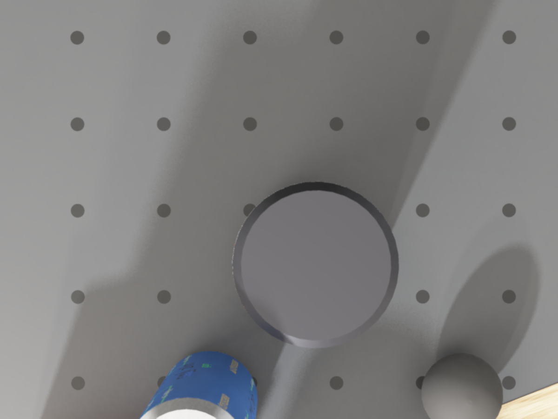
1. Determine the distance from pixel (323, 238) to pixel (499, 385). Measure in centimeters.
14.7 cm
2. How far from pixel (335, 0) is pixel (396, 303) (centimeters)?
17.1 cm
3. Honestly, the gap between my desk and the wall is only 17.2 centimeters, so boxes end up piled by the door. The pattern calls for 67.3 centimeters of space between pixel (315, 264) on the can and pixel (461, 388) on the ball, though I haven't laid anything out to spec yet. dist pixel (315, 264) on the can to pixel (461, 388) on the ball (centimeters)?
12.3 cm
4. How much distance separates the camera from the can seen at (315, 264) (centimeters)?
41.9 cm
